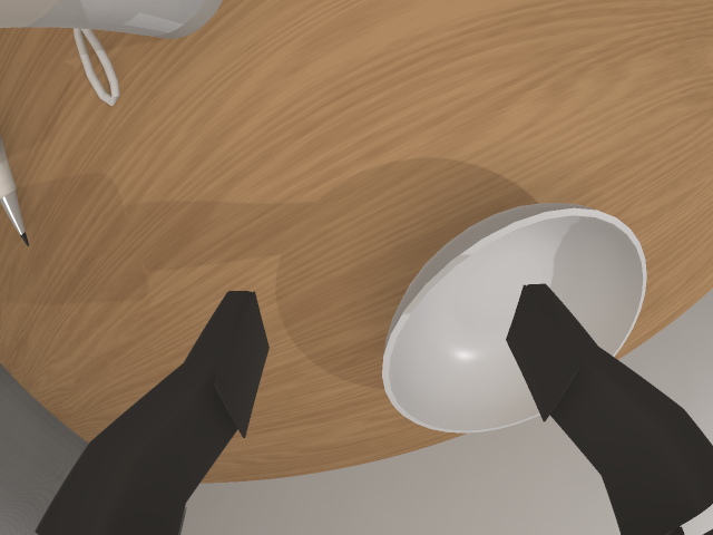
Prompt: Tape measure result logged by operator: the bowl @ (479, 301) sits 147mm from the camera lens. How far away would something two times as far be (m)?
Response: That comes to 0.294 m.

